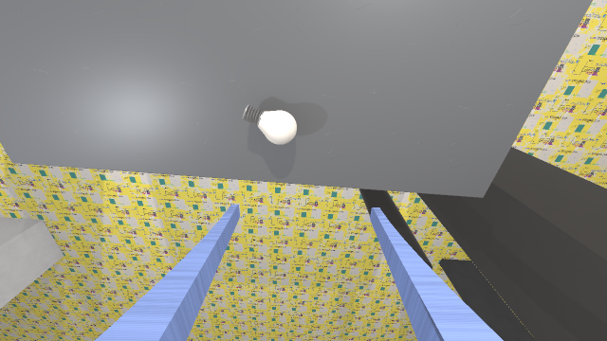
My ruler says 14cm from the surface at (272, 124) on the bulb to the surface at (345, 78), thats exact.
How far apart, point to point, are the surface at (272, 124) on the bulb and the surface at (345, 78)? 14cm
